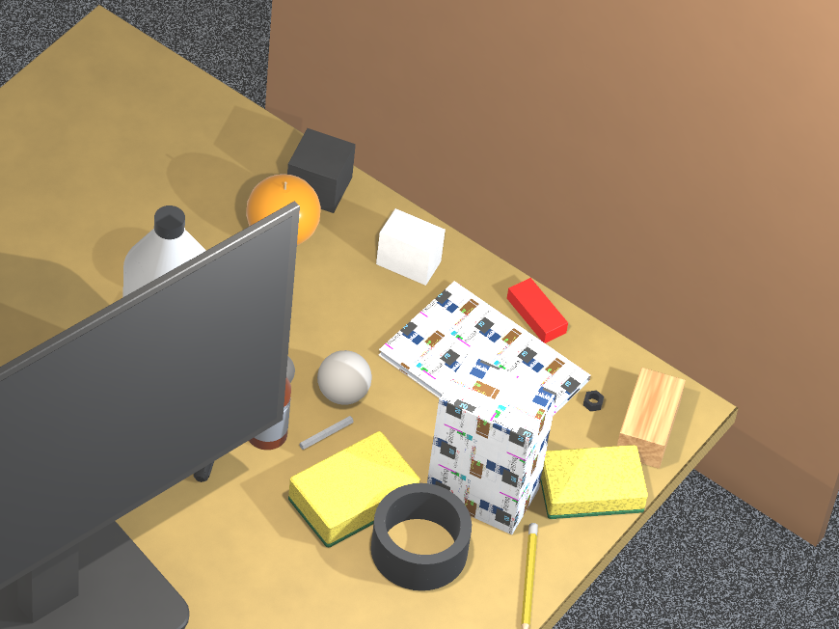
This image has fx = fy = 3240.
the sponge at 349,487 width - 8 centimeters
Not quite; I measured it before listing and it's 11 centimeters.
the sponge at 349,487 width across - 11 centimeters
